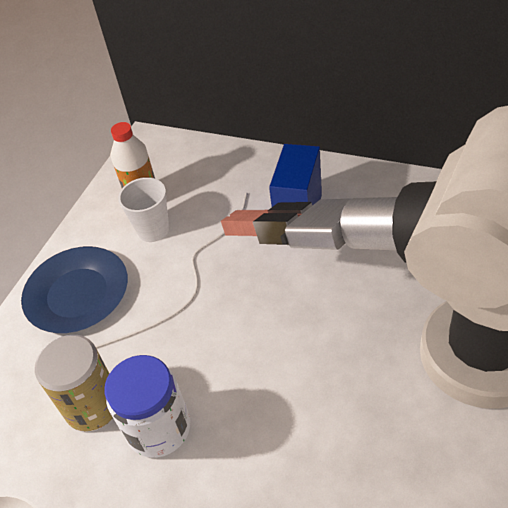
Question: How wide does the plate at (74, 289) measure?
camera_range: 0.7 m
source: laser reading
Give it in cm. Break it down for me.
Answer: Depth ≈ 70.0 cm (as stated)
Edge pixels: (24, 314), (123, 264)
Size in pixels = √((123 − 24)² + (314 − 264)²) = 111 px
Focal length ≈ 660 px
Actual size = depth × size in pixels ÷ focal length = 70.0 × 111 ÷ 660 = 11.8 cm
